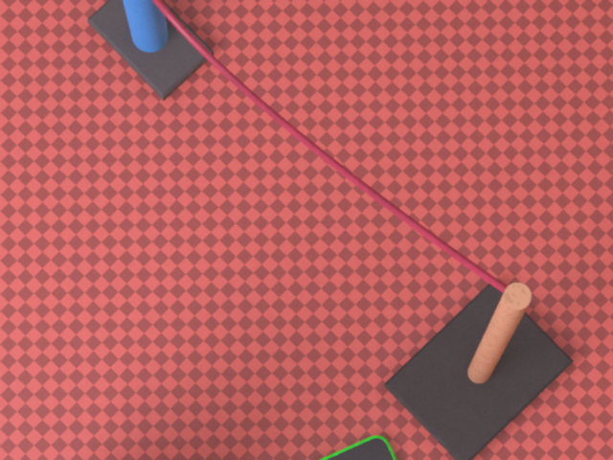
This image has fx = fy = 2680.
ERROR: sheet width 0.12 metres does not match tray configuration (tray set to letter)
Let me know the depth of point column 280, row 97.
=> 2.1 metres.
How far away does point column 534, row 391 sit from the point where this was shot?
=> 2 metres.
